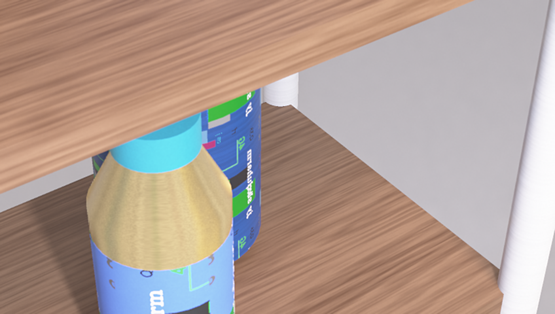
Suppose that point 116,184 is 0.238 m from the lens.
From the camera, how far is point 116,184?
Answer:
0.238 m
